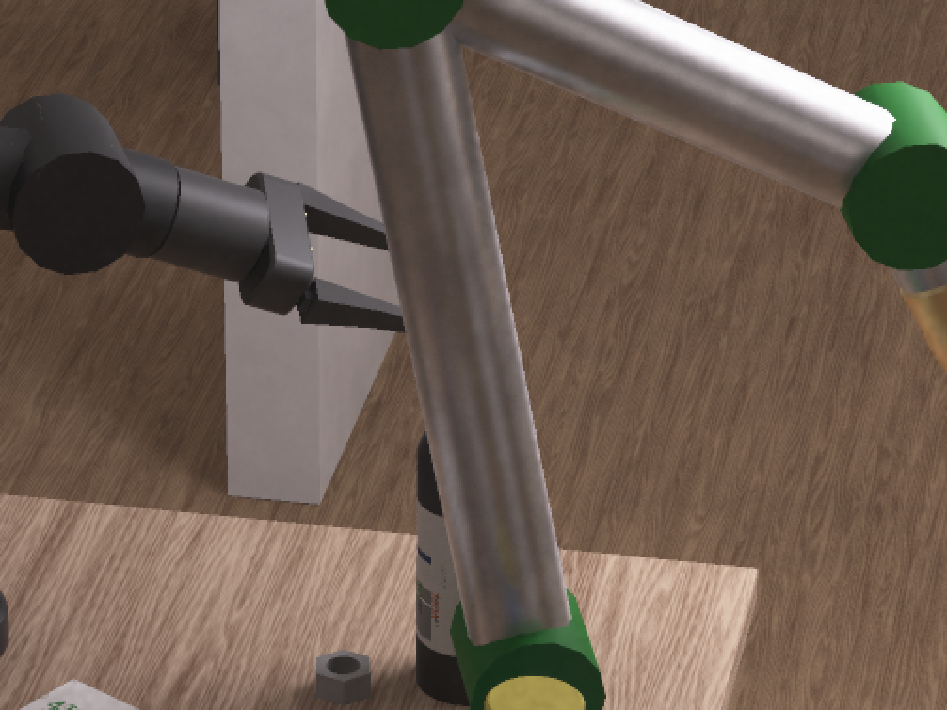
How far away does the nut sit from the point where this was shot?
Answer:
3.34 metres.
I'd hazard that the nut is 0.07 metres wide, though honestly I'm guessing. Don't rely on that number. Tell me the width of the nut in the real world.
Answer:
0.04 metres.
